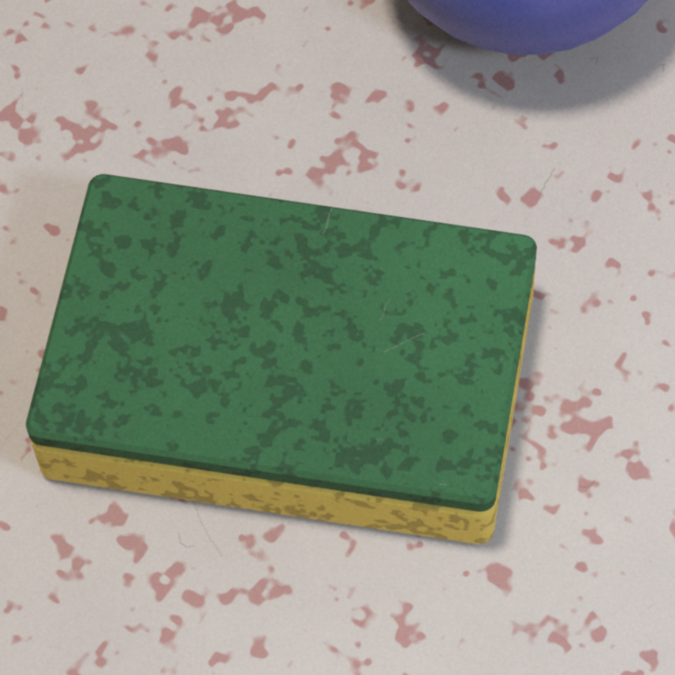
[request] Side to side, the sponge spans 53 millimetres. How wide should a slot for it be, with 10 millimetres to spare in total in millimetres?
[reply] 63 millimetres
